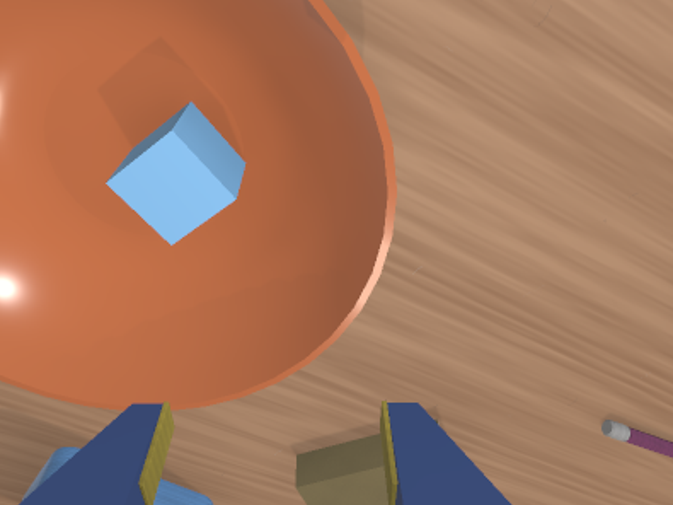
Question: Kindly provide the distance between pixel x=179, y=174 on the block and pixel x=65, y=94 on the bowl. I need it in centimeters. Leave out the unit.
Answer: 6.2

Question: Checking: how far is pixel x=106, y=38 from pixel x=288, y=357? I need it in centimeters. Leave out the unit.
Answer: 13.9

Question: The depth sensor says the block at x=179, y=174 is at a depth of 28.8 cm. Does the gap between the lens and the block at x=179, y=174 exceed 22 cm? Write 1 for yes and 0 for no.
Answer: 1

